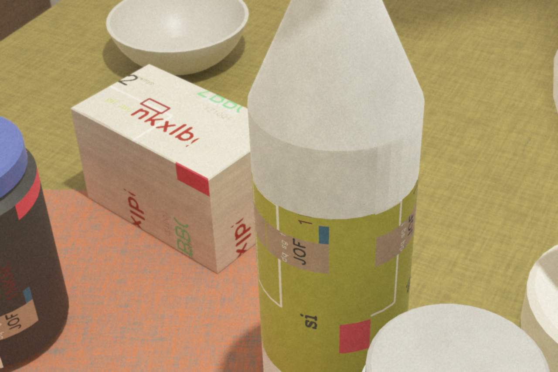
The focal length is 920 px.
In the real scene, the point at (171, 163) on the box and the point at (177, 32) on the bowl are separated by 0.29 m, point to point.
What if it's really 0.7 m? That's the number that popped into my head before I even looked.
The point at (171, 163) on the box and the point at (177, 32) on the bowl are 0.29 m apart.
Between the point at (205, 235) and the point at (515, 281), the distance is 0.19 m.
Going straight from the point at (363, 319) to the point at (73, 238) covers 0.26 m.
